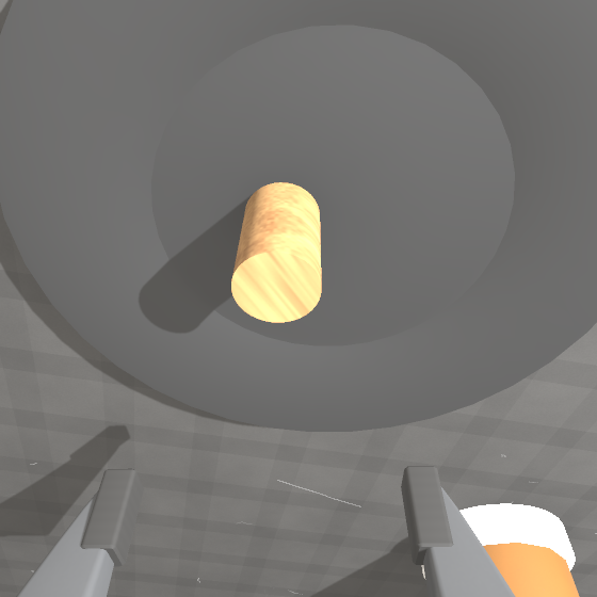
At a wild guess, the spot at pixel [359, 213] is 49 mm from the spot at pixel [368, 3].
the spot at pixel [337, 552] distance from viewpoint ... 348 mm
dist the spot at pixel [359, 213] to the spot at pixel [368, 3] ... 64 mm
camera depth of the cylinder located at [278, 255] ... 141 mm
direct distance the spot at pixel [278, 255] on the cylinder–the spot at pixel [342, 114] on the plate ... 50 mm
